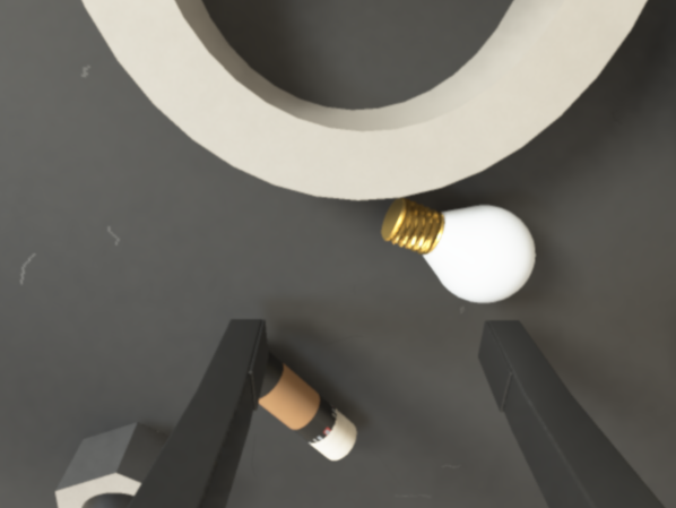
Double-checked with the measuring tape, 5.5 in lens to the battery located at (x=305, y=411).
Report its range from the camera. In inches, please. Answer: 5.5 in
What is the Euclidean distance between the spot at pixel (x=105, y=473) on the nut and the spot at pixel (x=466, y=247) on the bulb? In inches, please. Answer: 5.1 in
